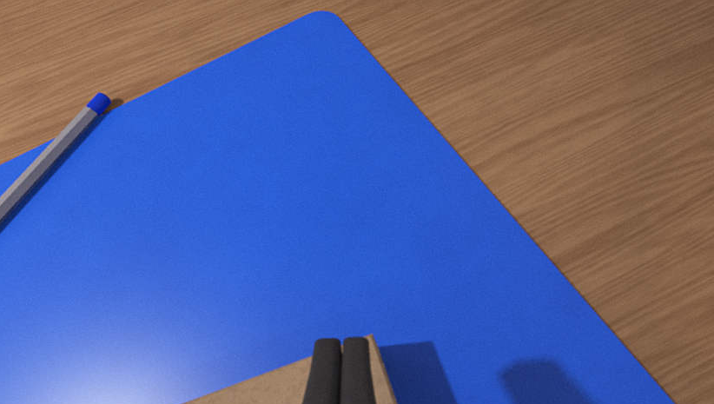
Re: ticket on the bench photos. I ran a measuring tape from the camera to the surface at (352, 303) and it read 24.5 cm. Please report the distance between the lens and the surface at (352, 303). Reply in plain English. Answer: Based on your figure, 24.5 cm.
